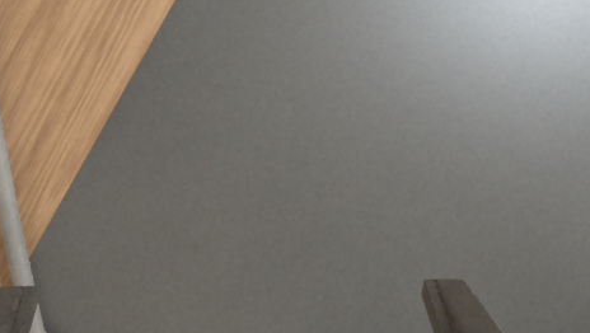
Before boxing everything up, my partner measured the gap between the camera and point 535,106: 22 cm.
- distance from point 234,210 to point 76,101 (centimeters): 5.4
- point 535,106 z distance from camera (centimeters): 22
